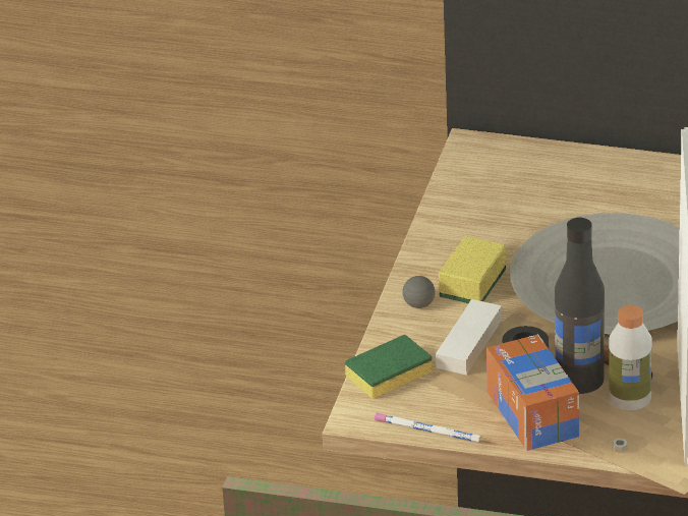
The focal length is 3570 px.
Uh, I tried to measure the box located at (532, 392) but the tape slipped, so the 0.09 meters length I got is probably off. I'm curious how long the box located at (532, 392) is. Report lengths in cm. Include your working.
Depth ≈ 429.7 cm
Edge pixels: (501, 344), (565, 439)
Apparent size = √((565 - 501)² + (439 - 344)²) = 115 px
Physical size = depth · apparent size / focal length = 429.7 · 115 / 3570 = 13.8 cm
